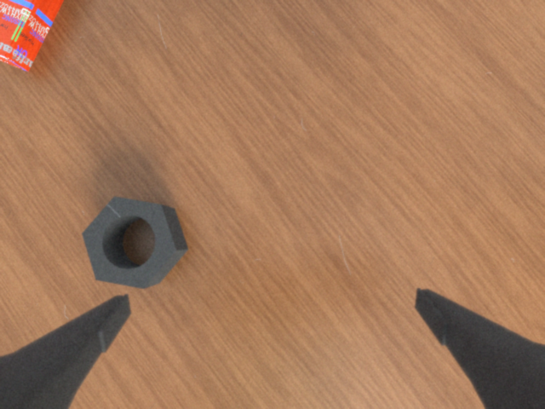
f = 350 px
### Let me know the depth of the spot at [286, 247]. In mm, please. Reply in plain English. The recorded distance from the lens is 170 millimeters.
That's 170 millimeters.

